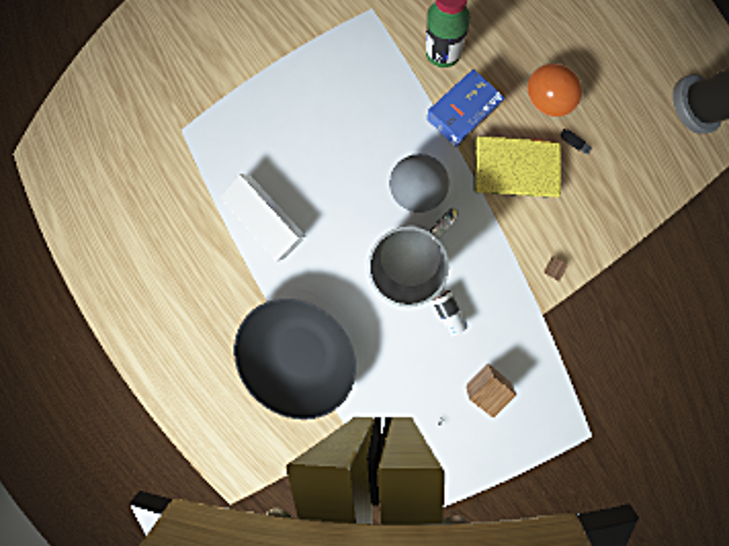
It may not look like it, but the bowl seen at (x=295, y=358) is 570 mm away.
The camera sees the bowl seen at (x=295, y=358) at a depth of 570 mm.
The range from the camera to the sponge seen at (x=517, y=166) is 463 mm.
